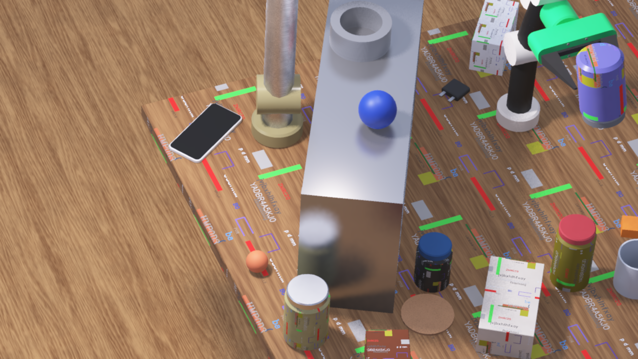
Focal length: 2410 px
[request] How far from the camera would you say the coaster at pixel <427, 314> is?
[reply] Close to 4.23 meters.
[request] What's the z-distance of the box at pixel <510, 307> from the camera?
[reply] 4.17 meters.
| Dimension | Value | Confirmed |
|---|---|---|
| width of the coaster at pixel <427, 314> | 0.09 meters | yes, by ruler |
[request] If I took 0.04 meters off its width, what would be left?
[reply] That comes to 0.05 meters.
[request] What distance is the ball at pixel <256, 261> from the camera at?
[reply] The camera is 4.12 meters from the ball at pixel <256, 261>.
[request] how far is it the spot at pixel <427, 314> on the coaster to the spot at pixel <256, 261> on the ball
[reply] I get 0.31 meters.
